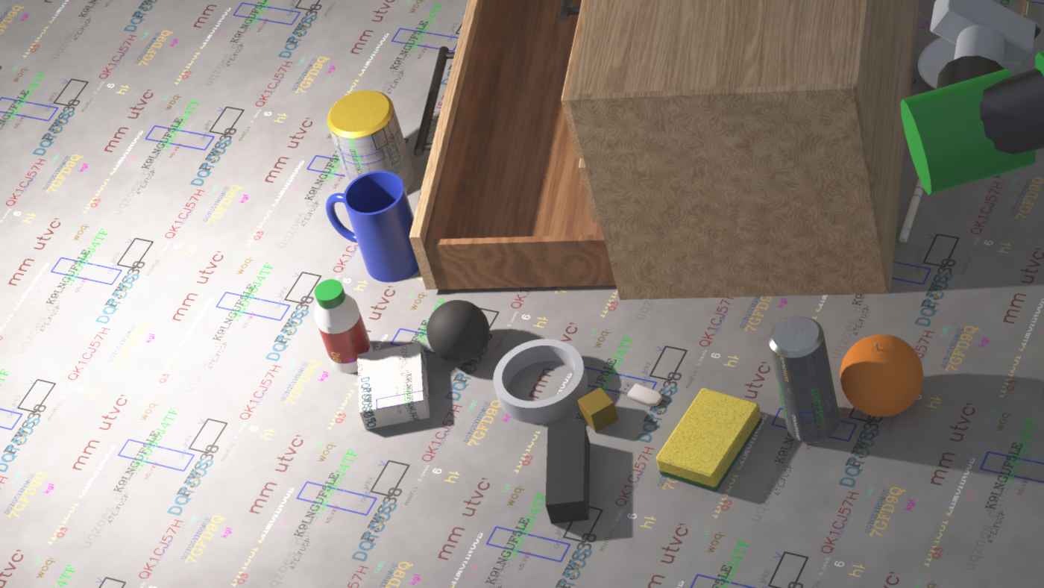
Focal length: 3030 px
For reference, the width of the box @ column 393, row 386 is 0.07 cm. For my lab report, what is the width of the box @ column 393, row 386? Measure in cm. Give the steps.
0.07 cm can't be right, so I'll go by the picture.
Depth: about 310.8 cm
Endpoints: (358, 392), (427, 379)
Apparent span = sqrt((427 - 358)^2 + (392 - 379)^2) = 70 px
Actual span = depth * apparent span / focal length = 310.8 * 70 / 3030 = 7.2 cm
